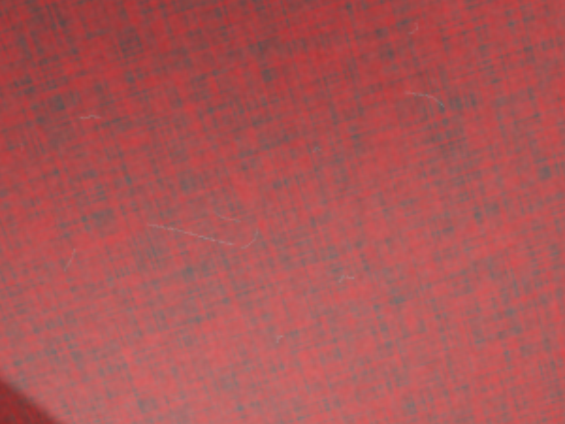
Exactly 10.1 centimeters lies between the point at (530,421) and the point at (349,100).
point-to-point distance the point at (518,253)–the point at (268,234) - 6.6 centimeters.
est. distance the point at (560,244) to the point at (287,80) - 8.3 centimeters.
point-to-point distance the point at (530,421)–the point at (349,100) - 10.1 centimeters.
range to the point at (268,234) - 23.8 centimeters.
